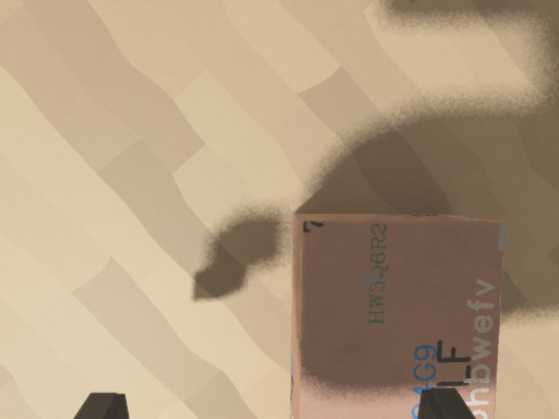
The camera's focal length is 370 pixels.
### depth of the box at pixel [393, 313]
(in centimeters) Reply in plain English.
The box at pixel [393, 313] sits about 11.1 cm away.

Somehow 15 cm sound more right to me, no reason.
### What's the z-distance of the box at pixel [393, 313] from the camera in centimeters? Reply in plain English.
11.1 cm from the camera.

